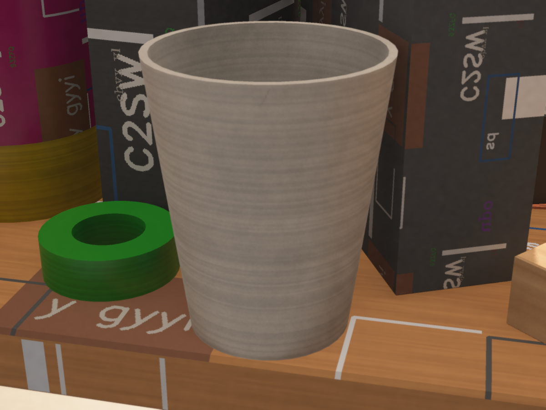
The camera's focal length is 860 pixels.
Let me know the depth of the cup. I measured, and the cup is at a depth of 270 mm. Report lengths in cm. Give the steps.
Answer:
Depth ≈ 27.0 cm (your figure)
There's nothing to calculate: the depth is 27.0 cm.
